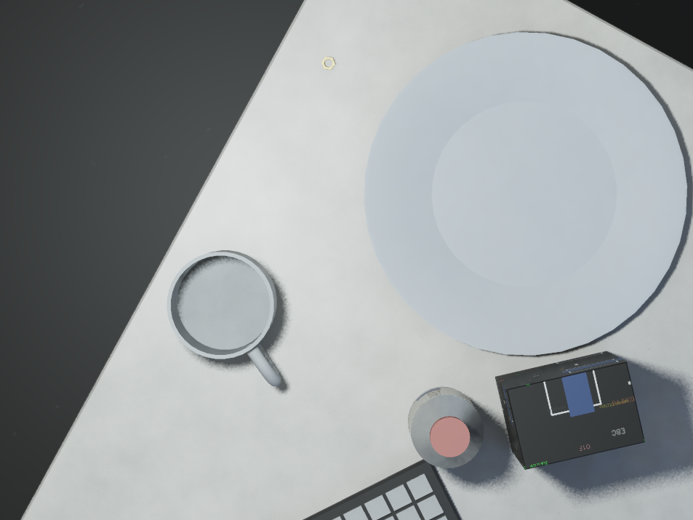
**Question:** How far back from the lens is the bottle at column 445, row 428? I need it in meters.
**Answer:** 2.03

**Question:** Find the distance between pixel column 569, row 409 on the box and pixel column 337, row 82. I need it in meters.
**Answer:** 0.35

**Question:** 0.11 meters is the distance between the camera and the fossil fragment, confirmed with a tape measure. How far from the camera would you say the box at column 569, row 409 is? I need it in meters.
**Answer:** 2.03

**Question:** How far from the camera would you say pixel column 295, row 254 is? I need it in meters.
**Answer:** 2.18

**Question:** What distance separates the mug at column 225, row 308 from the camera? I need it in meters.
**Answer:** 2.18

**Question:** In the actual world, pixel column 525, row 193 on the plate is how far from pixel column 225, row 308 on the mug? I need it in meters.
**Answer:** 0.26

